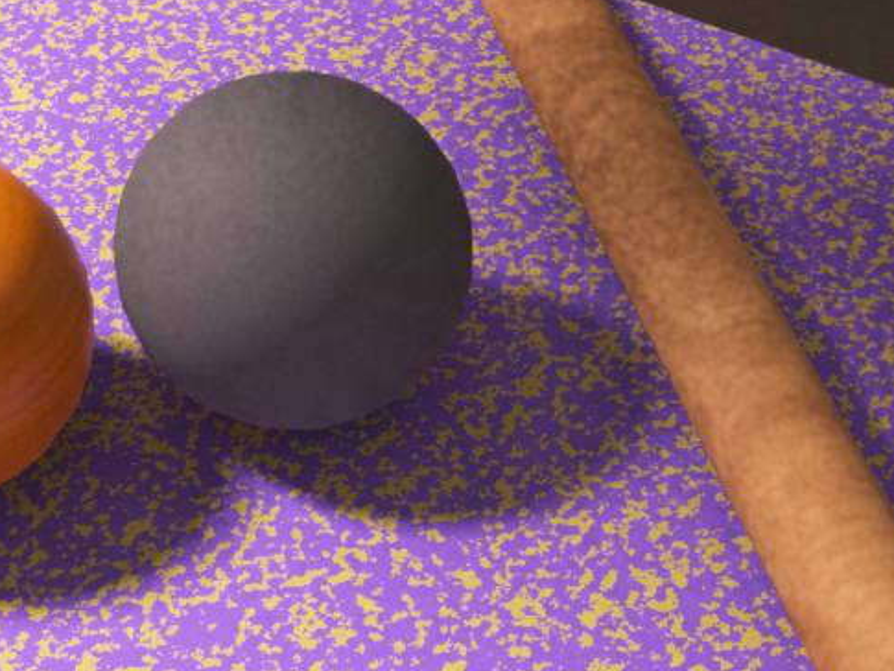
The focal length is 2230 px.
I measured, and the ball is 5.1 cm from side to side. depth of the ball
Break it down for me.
True size = 5.1 cm (your figure)
Opposite edges: (113, 249), (472, 249)
Size in pixels = 472 - 113 = 359 px
Depth = focal length * true size / size in pixels = 2230 * 5.1 / 359 = 31.7 cm
